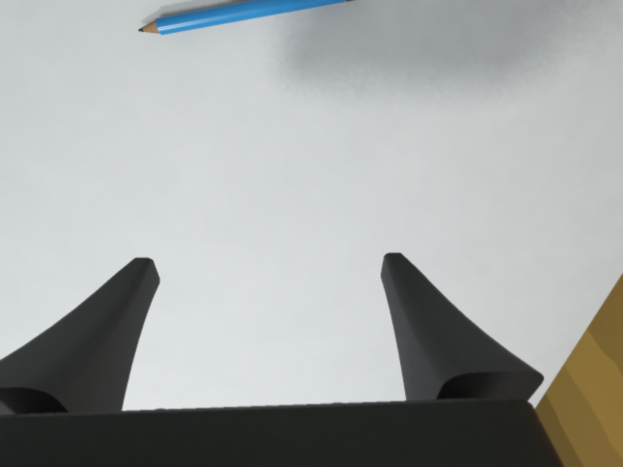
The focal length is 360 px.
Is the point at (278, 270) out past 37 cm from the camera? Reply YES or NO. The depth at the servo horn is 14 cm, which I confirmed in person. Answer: NO
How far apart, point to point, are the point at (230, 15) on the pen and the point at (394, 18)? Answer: About 8 cm
